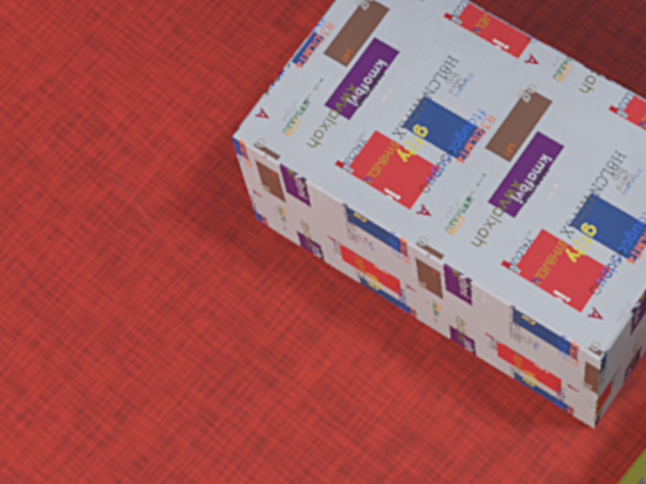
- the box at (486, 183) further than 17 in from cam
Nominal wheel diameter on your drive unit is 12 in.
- yes
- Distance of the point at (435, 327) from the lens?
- Estimated at 25.9 in.
